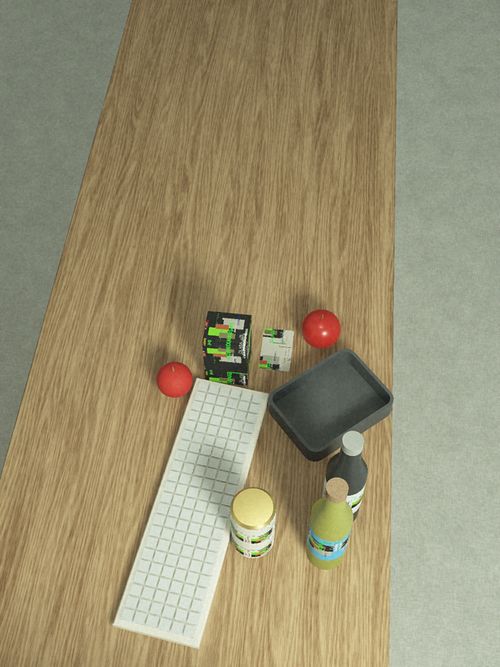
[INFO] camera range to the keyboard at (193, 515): 141 centimeters.
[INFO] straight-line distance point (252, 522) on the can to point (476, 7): 268 centimeters.
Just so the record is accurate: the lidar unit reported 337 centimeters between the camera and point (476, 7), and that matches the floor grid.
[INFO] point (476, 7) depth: 337 centimeters.
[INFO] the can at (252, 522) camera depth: 129 centimeters.
